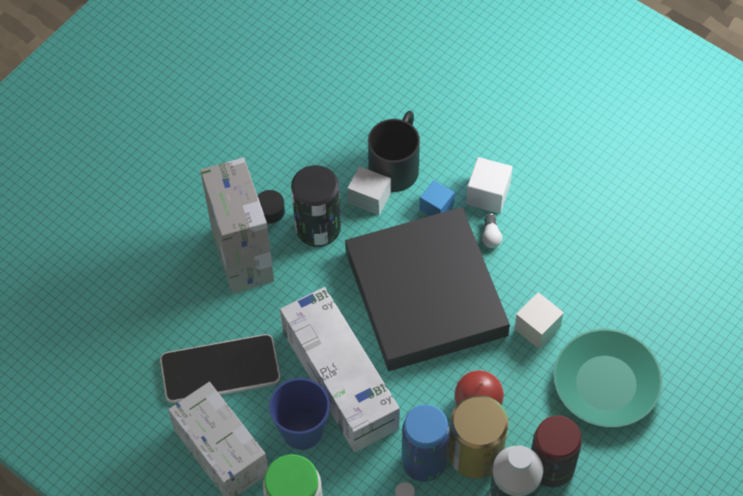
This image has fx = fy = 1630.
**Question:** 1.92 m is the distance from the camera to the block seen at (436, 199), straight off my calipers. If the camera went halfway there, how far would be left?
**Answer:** 0.96 m

